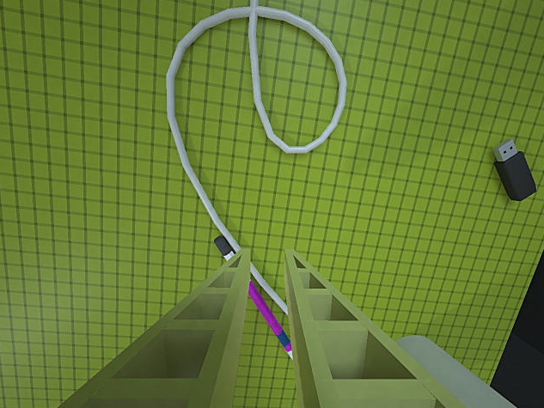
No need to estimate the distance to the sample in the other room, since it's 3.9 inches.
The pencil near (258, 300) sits 6.8 inches from the camera.
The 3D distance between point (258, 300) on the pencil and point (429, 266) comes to 5.7 inches.
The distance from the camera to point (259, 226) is 6.7 inches.
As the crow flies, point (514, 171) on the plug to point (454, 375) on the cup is 6.1 inches.
